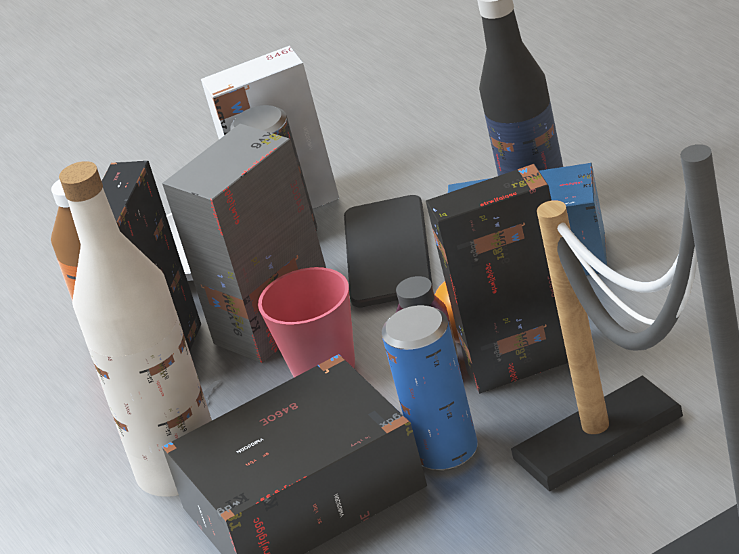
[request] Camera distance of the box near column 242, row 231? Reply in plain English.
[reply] 1.94 metres, roughly.
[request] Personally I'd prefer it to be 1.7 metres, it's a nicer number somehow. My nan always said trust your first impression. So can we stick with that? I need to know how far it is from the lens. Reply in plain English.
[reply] It's roughly 1.94 metres from the lens.
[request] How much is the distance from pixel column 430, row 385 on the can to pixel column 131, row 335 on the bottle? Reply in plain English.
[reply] Around 0.24 metres, point to point.
